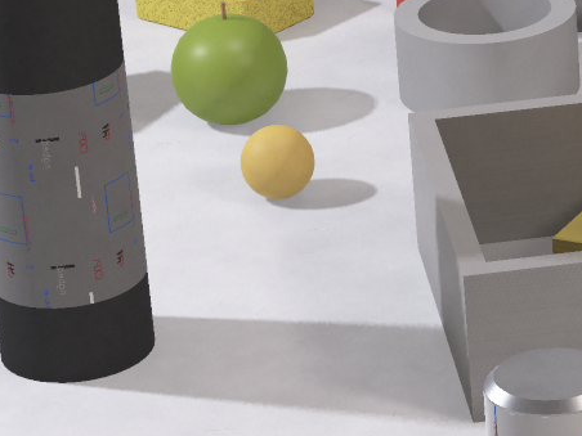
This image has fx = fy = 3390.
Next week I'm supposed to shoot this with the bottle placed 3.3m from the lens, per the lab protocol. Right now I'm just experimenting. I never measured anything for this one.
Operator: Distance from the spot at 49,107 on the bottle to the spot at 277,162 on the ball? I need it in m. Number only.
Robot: 0.24
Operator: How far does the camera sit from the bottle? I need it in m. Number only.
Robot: 1.57
